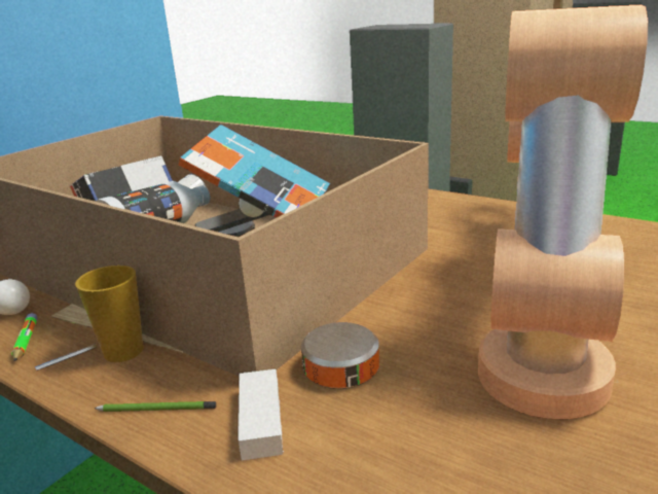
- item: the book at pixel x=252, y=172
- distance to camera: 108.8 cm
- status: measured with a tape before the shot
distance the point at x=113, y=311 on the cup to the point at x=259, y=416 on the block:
28.4 cm
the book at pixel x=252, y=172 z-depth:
108.8 cm
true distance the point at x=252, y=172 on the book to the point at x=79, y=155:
50.7 cm
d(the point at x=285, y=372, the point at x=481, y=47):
251.4 cm
